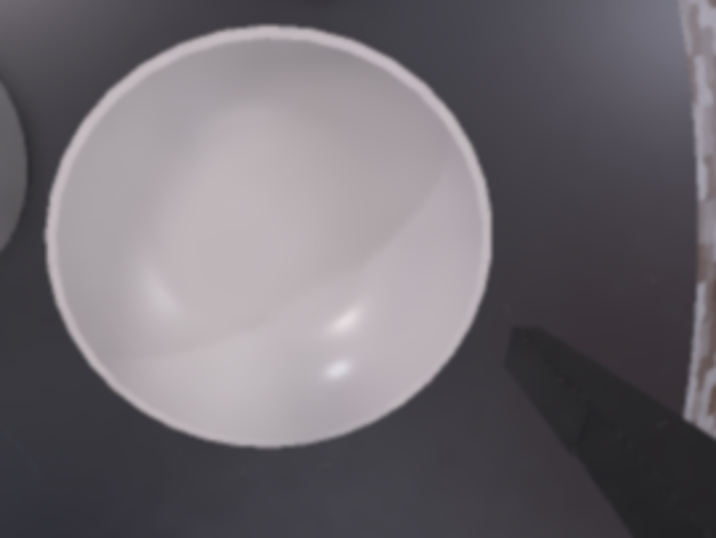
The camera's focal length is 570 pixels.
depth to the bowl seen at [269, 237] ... 199 mm
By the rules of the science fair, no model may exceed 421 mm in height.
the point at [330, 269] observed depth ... 208 mm
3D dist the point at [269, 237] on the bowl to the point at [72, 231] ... 68 mm
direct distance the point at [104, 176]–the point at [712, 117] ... 1383 mm
